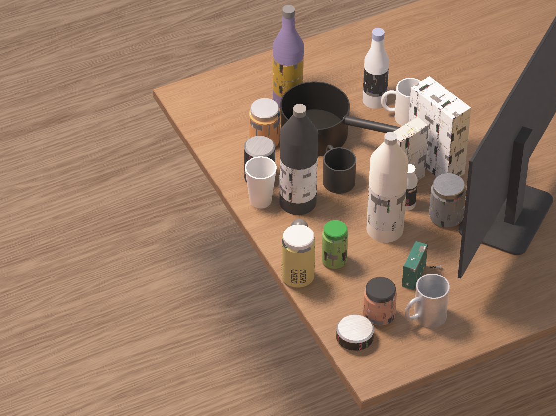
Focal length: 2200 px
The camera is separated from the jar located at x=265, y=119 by 5.31 metres.
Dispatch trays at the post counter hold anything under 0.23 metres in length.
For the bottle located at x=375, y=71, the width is 0.06 metres.
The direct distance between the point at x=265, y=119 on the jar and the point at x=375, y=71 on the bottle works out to 0.31 metres.
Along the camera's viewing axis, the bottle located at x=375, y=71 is 5.41 metres out.
